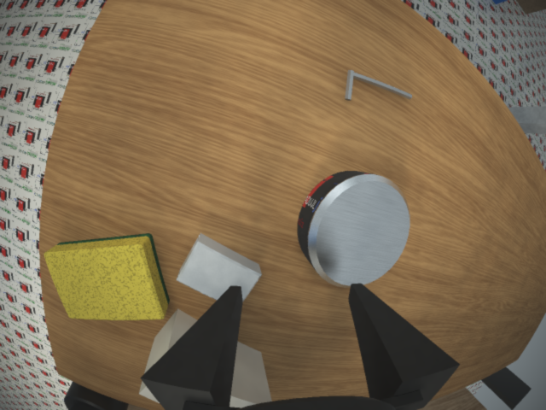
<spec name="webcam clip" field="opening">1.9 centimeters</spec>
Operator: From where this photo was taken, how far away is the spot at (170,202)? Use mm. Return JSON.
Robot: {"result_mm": 166}
